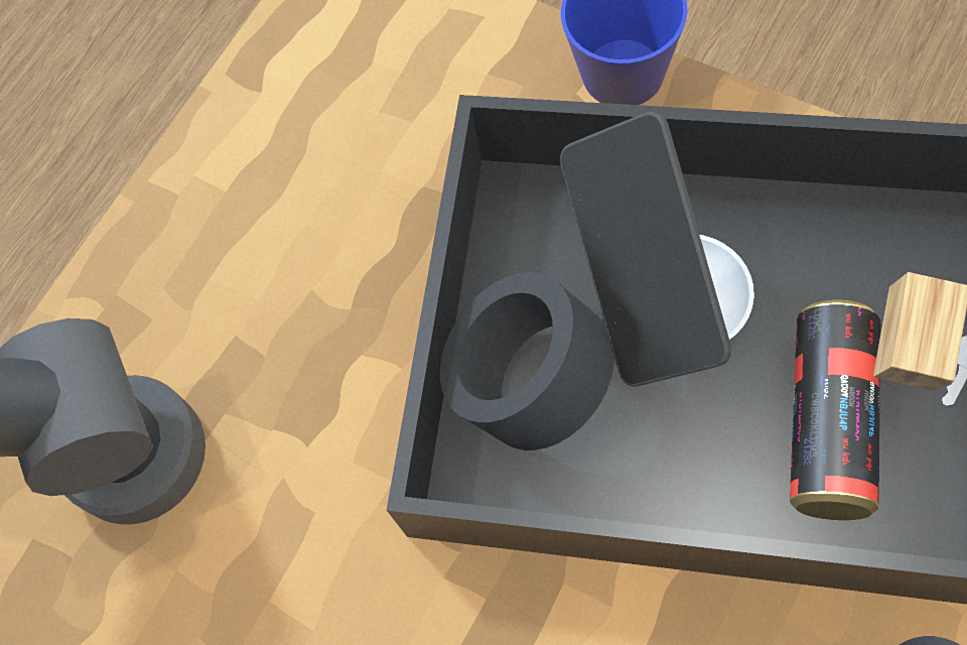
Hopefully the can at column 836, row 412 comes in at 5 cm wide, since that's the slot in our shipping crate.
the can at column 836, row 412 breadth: 5.1 cm
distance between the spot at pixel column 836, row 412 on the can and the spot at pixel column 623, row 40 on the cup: 35.2 cm
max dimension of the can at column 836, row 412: 13.9 cm
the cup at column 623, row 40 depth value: 89 cm
